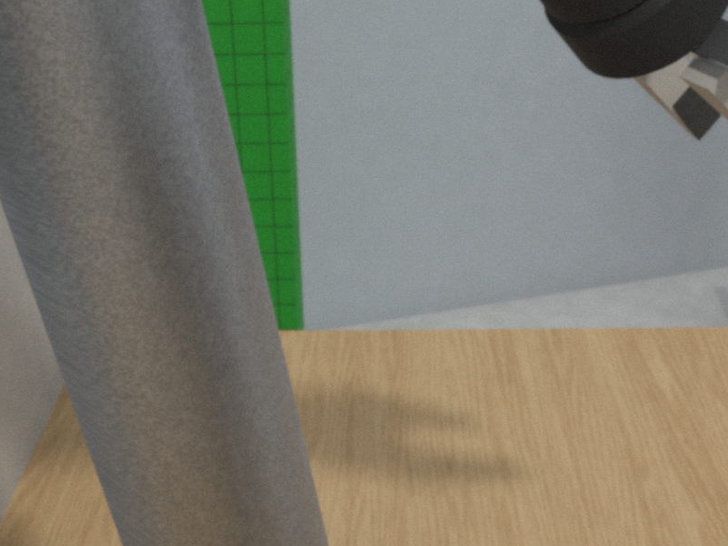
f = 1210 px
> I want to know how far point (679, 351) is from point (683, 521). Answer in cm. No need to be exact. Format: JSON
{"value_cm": 27}
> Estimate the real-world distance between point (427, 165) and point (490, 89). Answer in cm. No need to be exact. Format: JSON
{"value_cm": 24}
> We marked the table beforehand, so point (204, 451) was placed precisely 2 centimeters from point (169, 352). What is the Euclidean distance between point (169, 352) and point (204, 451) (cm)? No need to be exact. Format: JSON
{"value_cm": 2}
